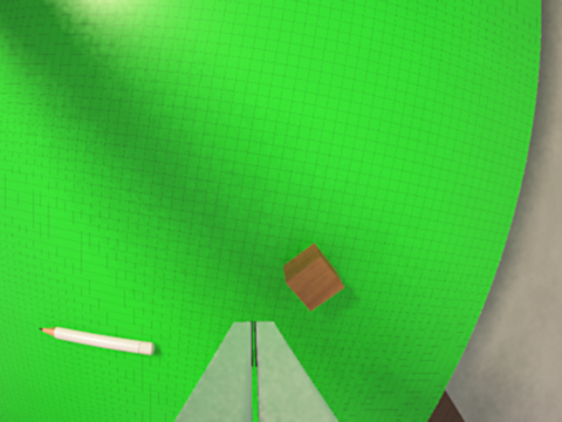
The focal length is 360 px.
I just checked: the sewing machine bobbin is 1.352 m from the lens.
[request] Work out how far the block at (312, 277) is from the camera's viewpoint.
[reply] Measured from the camera, the block at (312, 277) is 0.264 m away.
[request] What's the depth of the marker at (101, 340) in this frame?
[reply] Seen from the camera, the marker at (101, 340) lies at a depth of 0.294 m.
